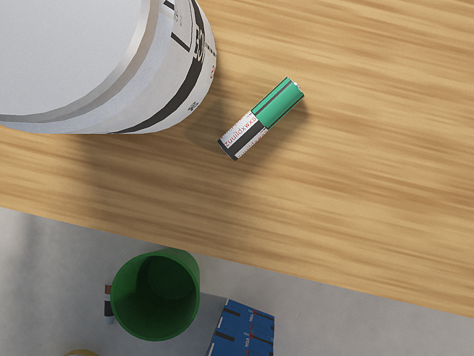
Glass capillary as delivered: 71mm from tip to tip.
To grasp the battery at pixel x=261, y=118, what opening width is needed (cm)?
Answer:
1.4
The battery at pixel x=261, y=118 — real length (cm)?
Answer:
5
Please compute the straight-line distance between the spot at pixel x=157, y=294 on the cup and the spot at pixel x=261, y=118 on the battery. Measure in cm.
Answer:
38.9
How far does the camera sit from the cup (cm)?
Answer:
60
